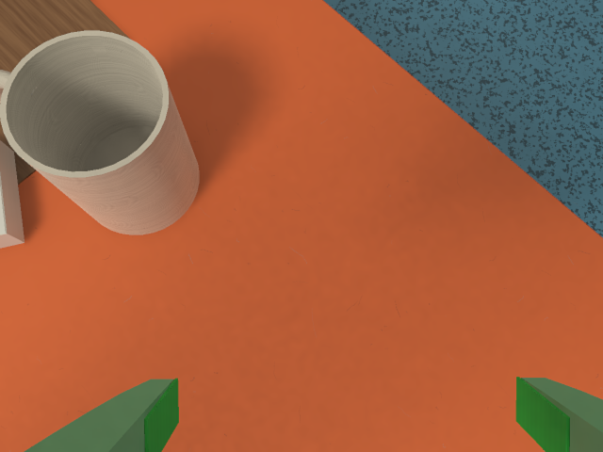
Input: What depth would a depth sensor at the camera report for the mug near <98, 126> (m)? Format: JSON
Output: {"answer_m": 0.34}
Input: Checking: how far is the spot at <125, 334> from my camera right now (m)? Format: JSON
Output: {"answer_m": 0.325}
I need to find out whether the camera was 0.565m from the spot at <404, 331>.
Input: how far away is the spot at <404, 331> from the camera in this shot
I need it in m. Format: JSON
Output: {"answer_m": 0.334}
